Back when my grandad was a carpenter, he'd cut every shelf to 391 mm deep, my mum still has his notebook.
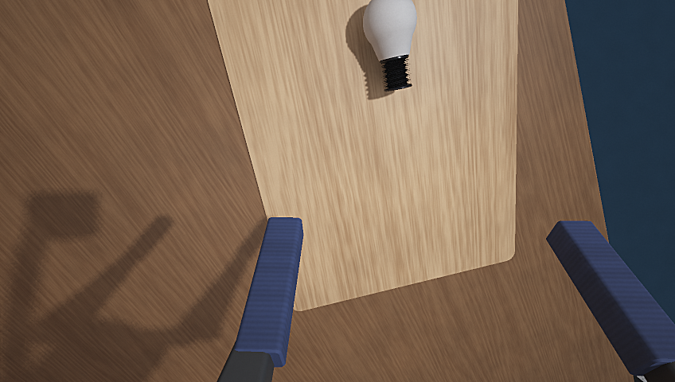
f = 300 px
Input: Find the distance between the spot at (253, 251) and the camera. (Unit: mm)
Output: 321 mm.
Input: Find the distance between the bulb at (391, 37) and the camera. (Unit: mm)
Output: 240 mm.
